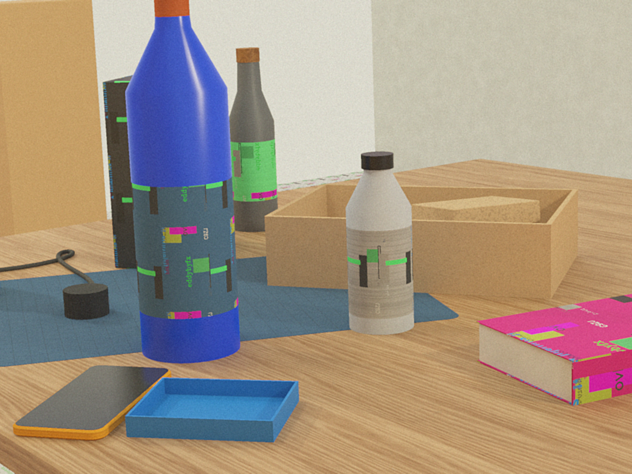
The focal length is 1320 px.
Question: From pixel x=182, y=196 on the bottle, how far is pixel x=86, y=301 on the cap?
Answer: ~0.233 m

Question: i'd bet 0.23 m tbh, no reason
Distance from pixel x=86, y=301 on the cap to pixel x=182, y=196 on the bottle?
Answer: ~0.233 m

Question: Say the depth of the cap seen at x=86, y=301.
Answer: ~1.295 m

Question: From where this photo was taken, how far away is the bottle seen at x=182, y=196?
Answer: ~1.116 m

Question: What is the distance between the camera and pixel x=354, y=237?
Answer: ~1.204 m

